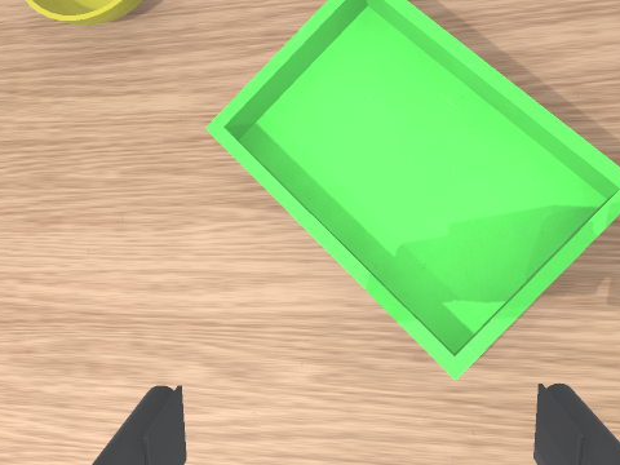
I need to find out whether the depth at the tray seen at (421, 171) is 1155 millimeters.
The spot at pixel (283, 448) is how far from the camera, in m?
0.248 metres.

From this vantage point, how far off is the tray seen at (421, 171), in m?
0.249 metres.

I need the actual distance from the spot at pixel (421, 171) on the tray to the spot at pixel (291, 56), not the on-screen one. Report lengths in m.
0.085 metres.

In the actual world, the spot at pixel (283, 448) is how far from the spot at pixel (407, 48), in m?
0.205 metres.

